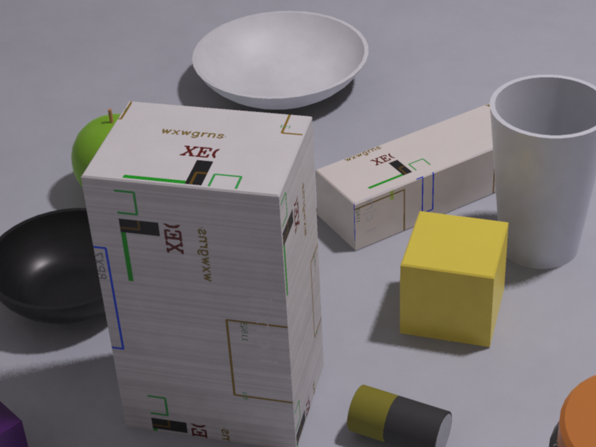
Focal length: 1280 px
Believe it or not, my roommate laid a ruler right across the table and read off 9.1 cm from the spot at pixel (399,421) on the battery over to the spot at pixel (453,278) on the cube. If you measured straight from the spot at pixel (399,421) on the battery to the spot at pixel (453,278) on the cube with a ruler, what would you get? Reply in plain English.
Taking depth into account, the spot at pixel (399,421) on the battery and the spot at pixel (453,278) on the cube are 9.1 cm apart.
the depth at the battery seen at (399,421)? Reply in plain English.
The camera sees the battery seen at (399,421) at a depth of 64.1 cm.
